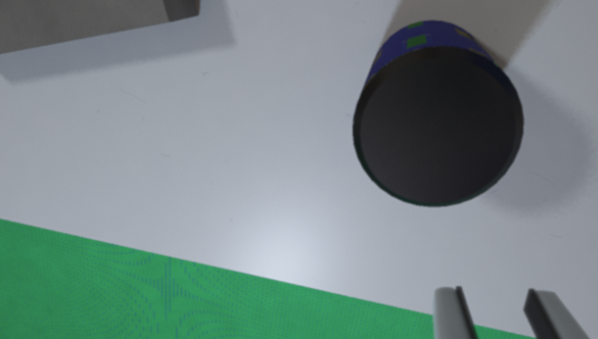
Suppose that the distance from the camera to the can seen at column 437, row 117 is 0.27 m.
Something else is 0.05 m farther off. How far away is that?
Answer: It works out to 0.32 m.
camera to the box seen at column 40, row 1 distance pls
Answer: The depth is 0.395 m.
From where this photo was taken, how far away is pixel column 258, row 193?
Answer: That's 0.486 m.
